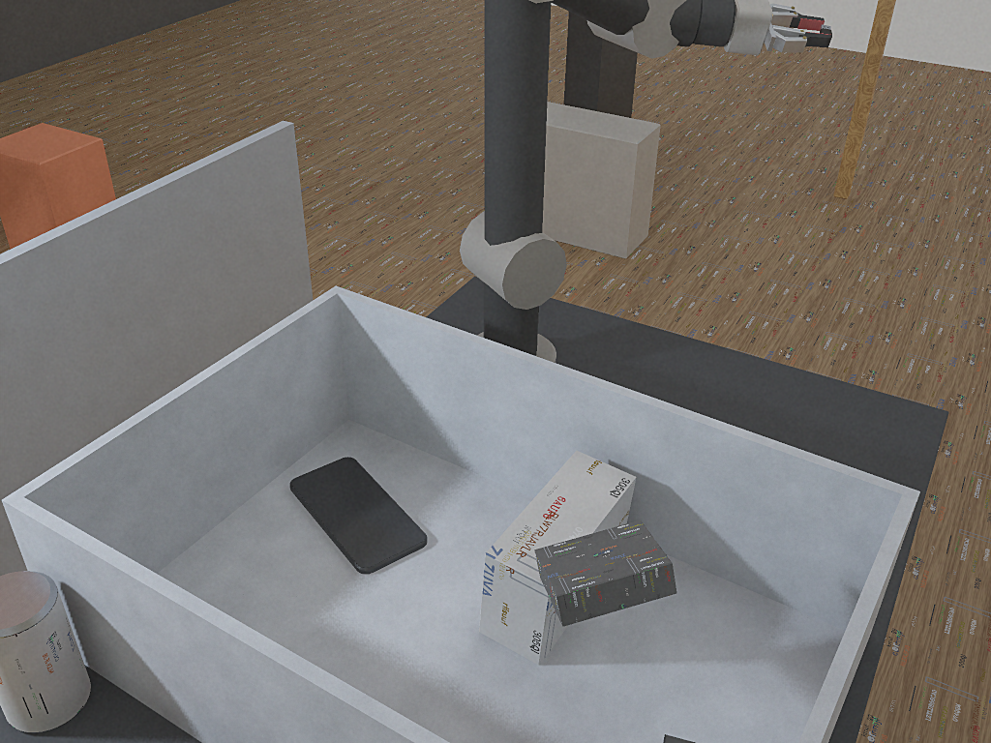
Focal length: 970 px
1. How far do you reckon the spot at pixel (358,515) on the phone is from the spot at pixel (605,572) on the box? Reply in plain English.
Estimated: 333 mm.
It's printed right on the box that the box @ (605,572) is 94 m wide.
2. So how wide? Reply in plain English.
I think there's been a mix-up: it looks like 94 mm, not 94 m.
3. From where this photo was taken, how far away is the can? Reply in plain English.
I'd estimate 728 mm.
